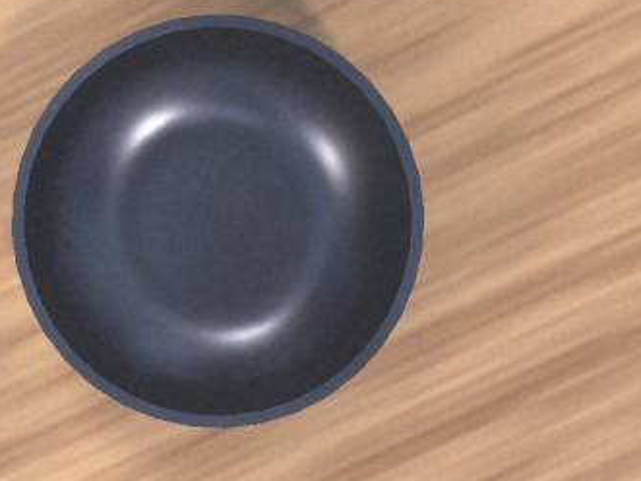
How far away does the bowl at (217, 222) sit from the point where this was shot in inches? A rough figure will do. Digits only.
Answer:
9
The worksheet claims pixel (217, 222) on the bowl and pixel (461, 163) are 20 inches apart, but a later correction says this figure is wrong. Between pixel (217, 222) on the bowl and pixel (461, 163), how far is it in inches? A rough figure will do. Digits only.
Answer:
3
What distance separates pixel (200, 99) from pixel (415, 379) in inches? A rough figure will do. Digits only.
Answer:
4
